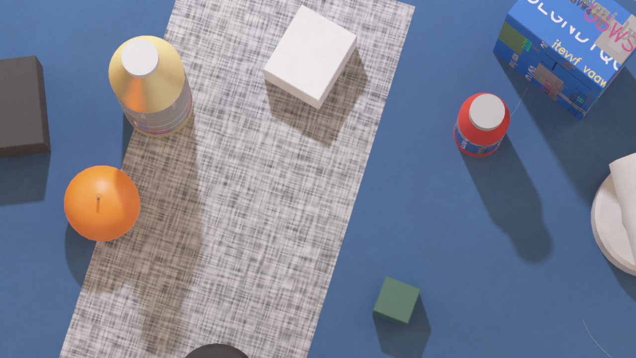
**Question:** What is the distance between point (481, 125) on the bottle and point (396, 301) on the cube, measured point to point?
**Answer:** 0.6 ft

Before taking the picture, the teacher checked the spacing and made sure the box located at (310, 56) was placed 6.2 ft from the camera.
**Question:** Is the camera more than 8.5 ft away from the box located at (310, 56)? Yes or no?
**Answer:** No

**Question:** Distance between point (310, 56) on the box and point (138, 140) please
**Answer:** 0.6 ft

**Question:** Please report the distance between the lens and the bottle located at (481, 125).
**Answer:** 6 ft

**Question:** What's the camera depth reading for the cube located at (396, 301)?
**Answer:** 6.1 ft

